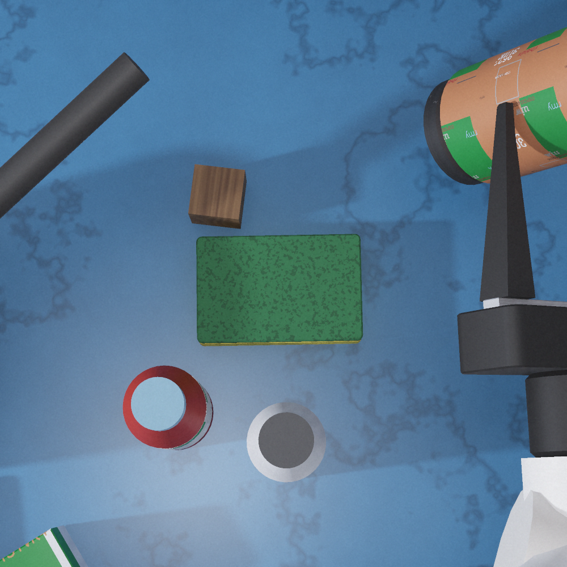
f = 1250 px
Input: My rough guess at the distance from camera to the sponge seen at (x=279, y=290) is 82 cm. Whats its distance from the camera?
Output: 80.6 cm
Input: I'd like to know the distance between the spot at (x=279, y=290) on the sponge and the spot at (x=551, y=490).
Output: 22.5 cm
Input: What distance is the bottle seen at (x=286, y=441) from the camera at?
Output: 67.4 cm
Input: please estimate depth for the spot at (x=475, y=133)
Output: 73.1 cm
